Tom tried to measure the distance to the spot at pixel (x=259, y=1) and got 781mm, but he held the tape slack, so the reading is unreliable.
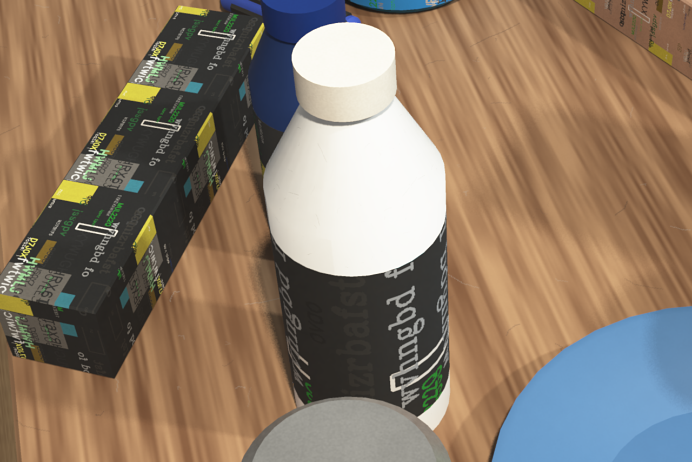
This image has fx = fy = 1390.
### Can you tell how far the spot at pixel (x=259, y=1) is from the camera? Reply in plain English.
Depth: 660mm.

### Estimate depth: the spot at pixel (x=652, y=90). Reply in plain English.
It's about 624mm away.

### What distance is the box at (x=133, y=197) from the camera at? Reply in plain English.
Somewhere near 541mm.

